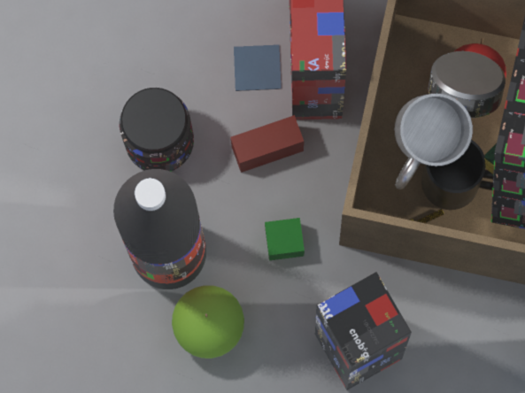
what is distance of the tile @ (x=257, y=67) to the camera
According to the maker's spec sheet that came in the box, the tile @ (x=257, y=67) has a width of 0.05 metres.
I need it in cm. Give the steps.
True span ≈ 5.0 cm (as stated)
Opposite edges: (235, 68), (280, 66)
Span in pixels = √((280 - 235)² + (68 - 66)²) = 45 px
Focal length ≈ 1980 px
Distance from the camera = focal length × true span / span in pixels = 1980 × 5.0 / 45 = 220.0 cm
